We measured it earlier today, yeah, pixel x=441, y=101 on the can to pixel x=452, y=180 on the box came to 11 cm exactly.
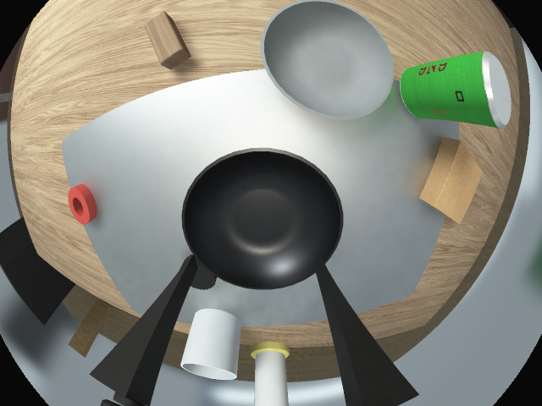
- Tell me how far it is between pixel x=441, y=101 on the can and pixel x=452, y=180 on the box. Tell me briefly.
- Based on your figure, 11 cm.
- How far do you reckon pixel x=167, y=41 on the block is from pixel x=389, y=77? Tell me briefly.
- I get 20 cm.
